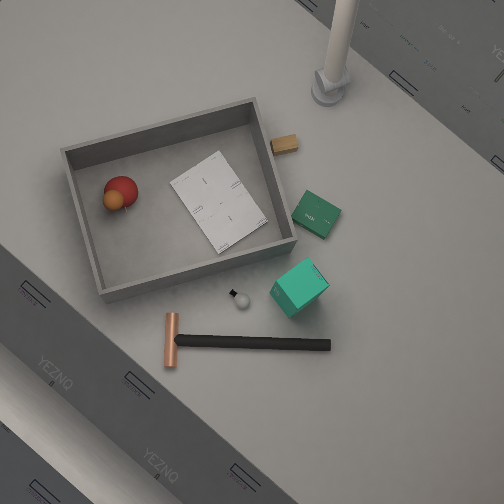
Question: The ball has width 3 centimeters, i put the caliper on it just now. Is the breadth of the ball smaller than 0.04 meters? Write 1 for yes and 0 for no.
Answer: 1

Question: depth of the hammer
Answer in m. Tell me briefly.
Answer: 1.62 meters from the camera.

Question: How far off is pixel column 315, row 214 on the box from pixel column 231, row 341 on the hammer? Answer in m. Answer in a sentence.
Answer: I get 0.23 meters.

